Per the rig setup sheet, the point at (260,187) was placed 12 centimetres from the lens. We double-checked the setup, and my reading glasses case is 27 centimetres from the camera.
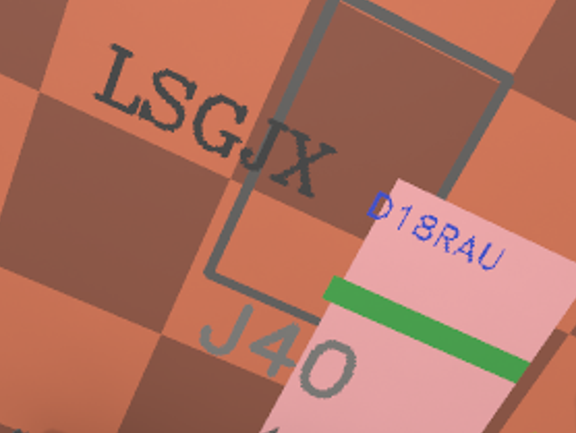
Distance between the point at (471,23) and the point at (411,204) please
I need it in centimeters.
roughly 3 centimetres
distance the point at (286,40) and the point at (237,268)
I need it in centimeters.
roughly 4 centimetres
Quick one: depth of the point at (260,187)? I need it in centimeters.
12 centimetres
